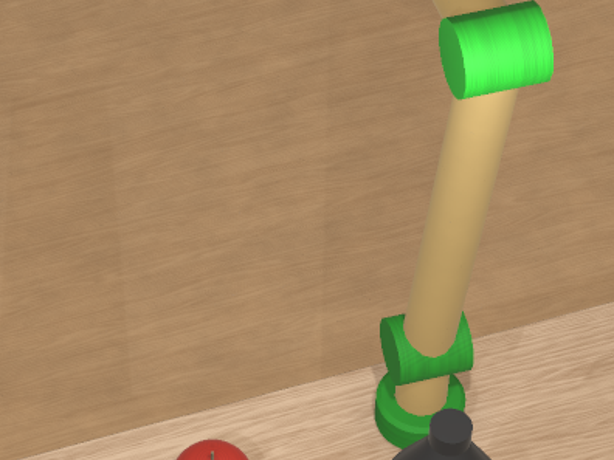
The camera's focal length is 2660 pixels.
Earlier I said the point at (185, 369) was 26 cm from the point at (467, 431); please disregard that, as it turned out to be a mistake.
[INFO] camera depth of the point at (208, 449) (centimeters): 215
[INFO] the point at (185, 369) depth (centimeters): 333
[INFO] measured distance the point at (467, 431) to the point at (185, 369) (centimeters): 149
